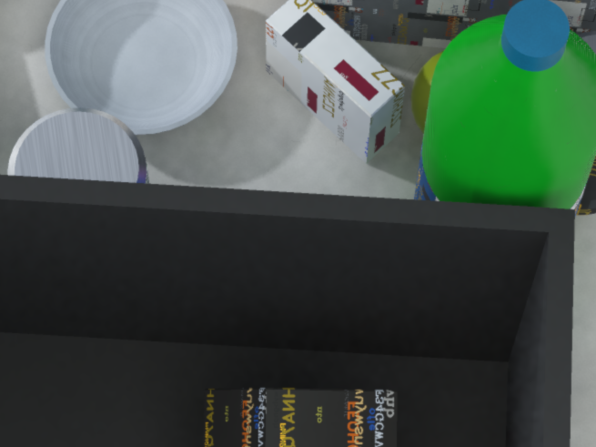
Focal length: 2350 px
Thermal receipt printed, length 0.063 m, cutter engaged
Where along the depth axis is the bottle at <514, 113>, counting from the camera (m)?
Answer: 1.102 m
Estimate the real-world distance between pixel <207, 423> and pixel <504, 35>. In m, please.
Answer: 0.284 m
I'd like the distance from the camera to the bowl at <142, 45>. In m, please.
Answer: 1.401 m
